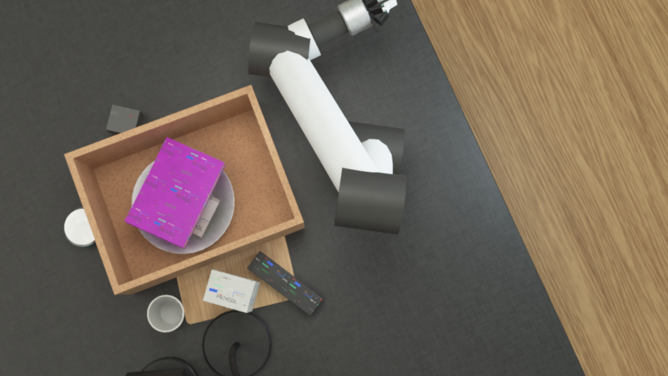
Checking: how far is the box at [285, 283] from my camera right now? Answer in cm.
194 cm
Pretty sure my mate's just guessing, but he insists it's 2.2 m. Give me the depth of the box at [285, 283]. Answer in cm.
194 cm
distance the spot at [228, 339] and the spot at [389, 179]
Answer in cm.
58 cm
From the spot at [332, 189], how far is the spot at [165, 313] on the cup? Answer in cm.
45 cm
